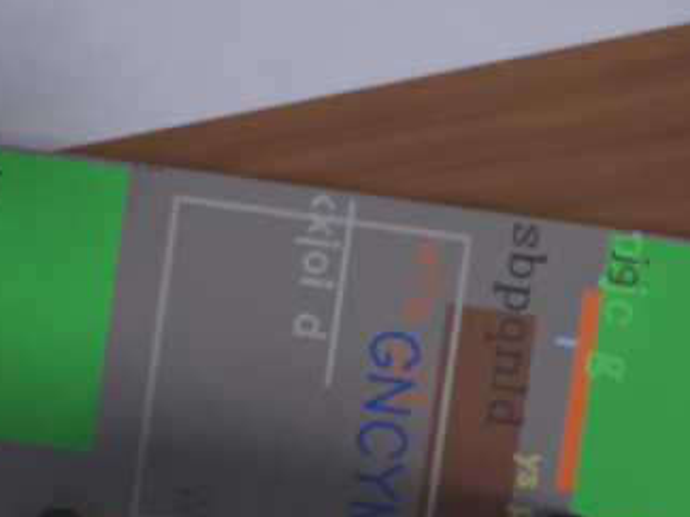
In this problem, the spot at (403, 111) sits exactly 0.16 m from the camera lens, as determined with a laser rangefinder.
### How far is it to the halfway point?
That would be 0.08 m.

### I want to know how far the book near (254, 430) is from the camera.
Seen from the camera, the book near (254, 430) lies at a depth of 0.13 m.

